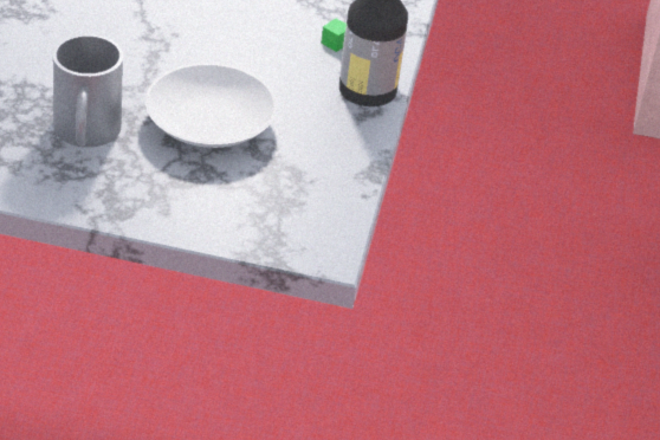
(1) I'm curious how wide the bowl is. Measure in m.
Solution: The bowl: about 0.13 m.
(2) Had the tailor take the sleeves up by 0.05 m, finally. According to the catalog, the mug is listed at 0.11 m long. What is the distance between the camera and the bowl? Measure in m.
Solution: The depth is 1.78 m.
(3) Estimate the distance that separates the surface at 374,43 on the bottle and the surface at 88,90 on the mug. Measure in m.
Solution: Straight line: 0.29 m.
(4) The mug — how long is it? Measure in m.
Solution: It's 0.11 m long.
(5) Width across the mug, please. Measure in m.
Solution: 0.06 m wide.
